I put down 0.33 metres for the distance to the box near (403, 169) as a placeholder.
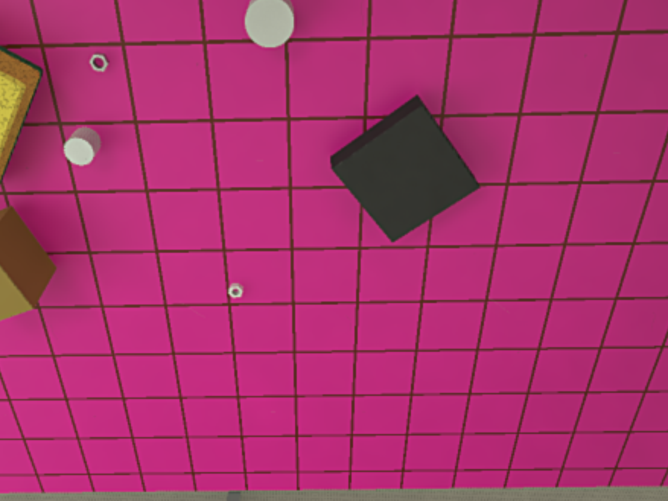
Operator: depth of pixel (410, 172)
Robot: Roughly 0.415 metres
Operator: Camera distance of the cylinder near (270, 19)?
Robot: Roughly 0.358 metres
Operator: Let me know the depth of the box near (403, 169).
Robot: Roughly 0.414 metres
